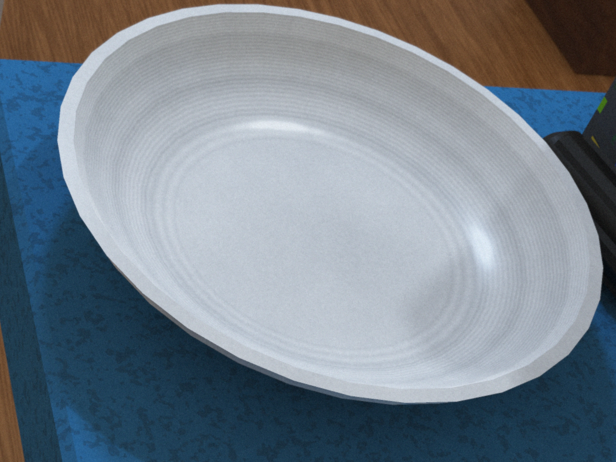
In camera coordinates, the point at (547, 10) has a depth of 1762 millimeters.
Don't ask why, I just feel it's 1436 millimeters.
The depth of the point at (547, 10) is 1762 millimeters.
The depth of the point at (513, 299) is 256 millimeters.
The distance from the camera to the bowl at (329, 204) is 268 millimeters.
